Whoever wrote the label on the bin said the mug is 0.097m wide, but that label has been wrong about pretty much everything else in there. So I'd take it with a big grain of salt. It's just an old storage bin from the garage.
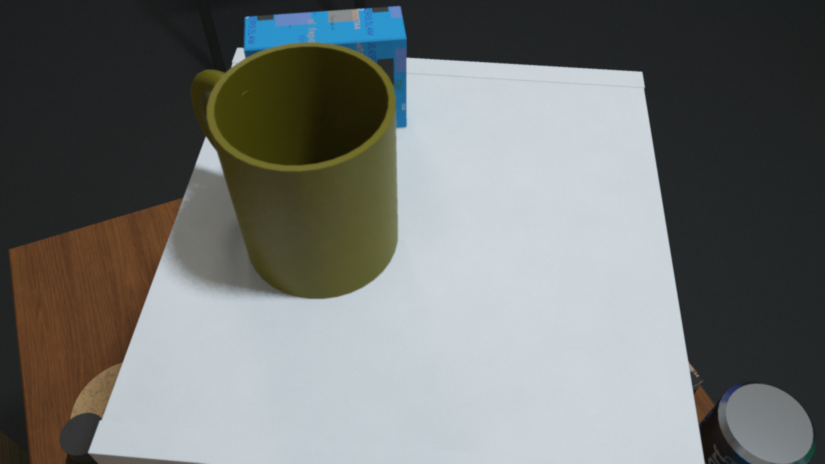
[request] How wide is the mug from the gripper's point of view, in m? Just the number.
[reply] 0.075
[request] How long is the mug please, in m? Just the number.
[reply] 0.12
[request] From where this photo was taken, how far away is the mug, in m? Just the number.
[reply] 0.359
